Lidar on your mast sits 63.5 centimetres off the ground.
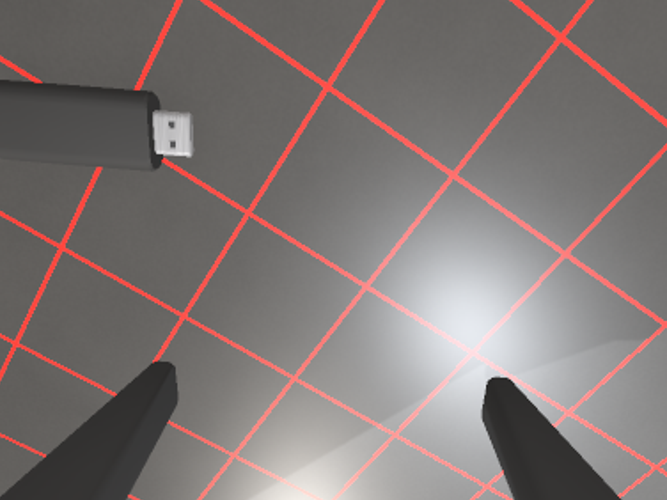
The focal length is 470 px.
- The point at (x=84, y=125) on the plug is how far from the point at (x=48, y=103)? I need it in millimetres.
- 7mm.
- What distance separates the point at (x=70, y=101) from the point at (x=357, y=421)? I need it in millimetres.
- 95mm.
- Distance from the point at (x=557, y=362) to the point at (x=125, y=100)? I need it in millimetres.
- 109mm.
